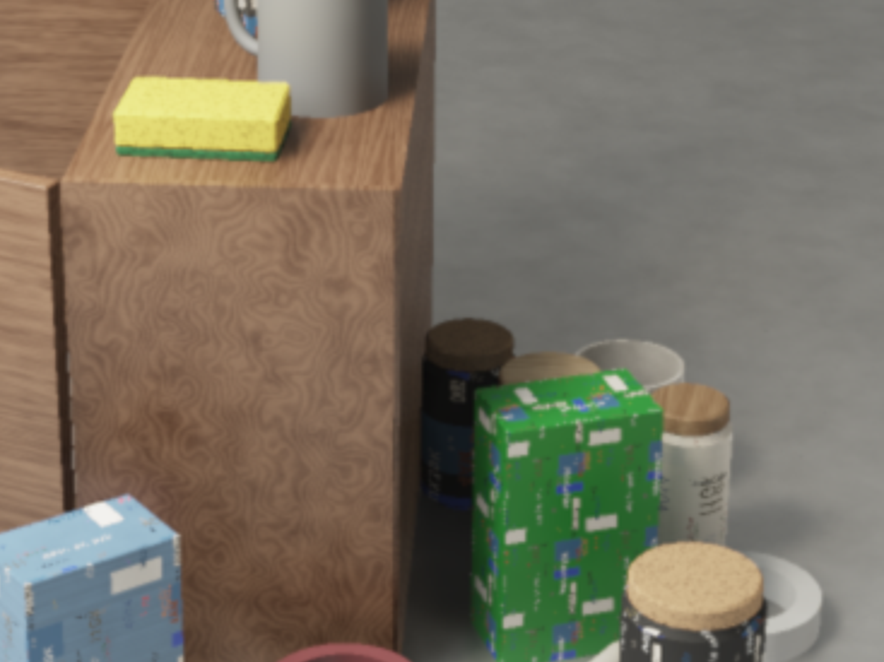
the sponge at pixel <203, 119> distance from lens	151 centimetres
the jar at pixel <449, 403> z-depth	180 centimetres
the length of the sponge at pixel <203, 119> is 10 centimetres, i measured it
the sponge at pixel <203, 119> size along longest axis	10 centimetres
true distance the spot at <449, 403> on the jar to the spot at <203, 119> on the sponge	36 centimetres
